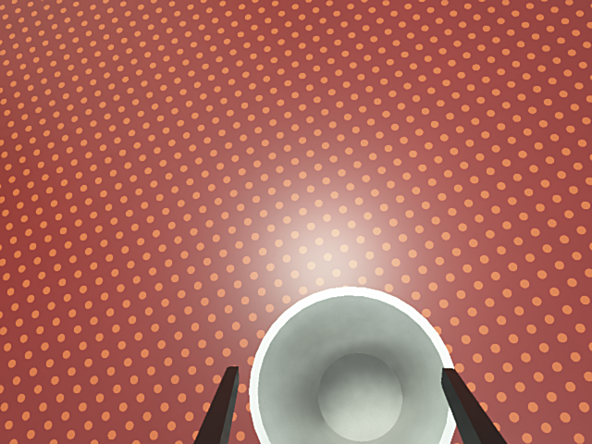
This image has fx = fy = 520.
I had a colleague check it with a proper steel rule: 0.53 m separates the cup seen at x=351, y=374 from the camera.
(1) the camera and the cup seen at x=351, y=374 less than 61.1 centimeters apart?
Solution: Yes.
